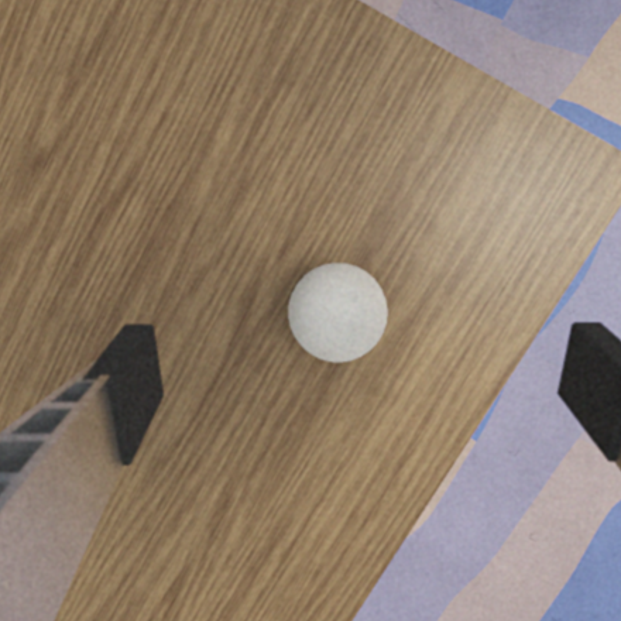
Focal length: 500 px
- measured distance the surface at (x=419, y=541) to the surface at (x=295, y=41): 0.249 meters
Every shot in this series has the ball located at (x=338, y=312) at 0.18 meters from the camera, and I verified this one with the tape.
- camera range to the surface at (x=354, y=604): 0.246 meters
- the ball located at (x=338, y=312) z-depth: 0.18 meters
